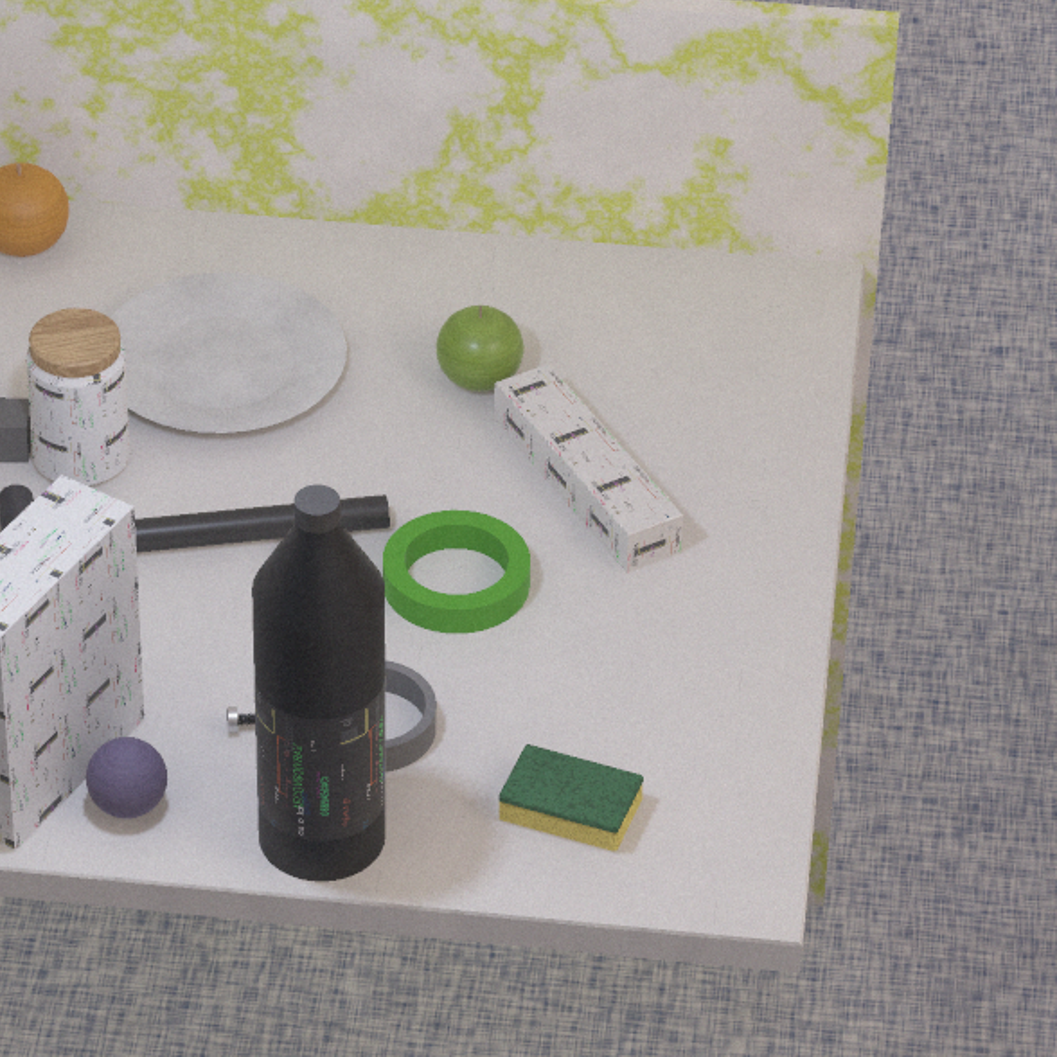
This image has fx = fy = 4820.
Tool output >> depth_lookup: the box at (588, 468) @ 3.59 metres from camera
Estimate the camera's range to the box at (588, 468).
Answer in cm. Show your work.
Depth ≈ 359.0 cm, as given
There's nothing to calculate: the depth is 359.0 cm.
